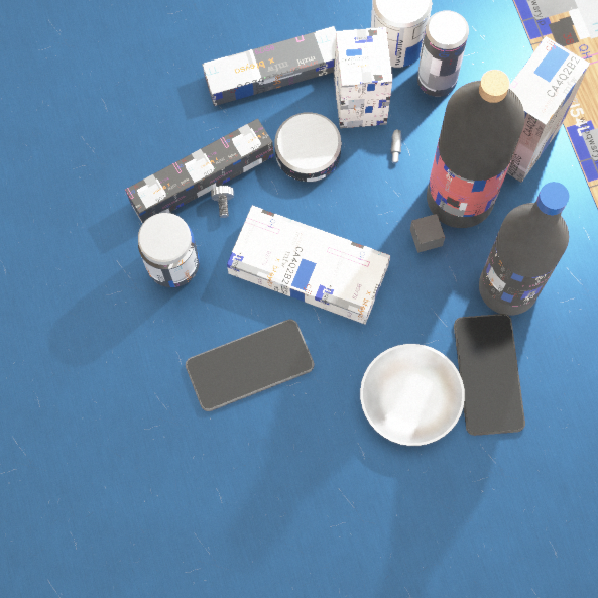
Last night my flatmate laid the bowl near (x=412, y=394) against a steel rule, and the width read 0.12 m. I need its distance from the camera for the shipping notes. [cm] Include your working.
Physical span ~ 12.0 cm (from the question)
Endpoints: (375, 358), (448, 430)
Apparent span = sqrt((448 - 375)**2 + (430 - 358)**2) = 103 px
Focal length ~ 1210 px
Distance = focal length * physical span / apparent span = 1210 * 12.0 / 103 = 141.0 cm
